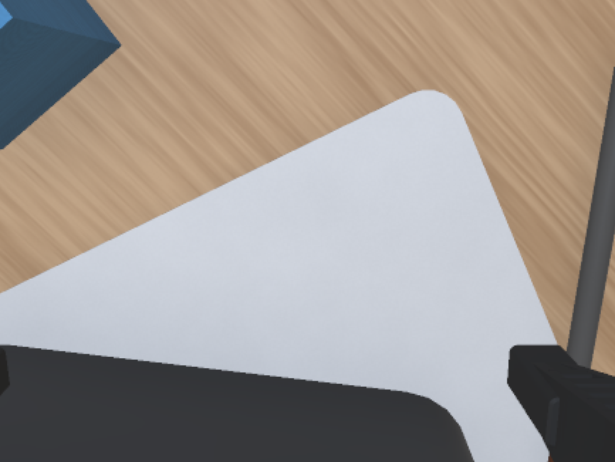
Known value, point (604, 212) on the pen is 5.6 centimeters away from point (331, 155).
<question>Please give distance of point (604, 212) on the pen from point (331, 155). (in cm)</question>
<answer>5.6 centimeters.</answer>
